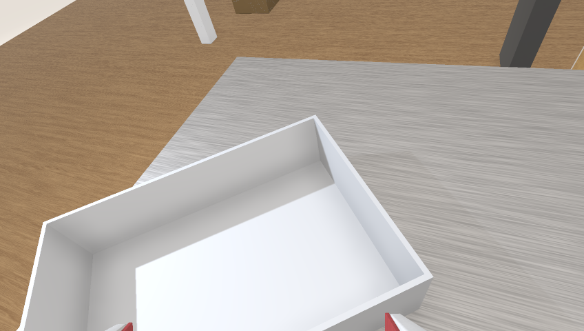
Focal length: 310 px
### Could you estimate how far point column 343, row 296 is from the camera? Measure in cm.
30

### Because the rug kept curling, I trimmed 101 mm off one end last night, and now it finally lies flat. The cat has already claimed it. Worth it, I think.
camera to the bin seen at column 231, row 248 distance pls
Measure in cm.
35.5

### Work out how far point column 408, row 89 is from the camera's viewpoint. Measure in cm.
48.6

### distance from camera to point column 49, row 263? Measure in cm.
31

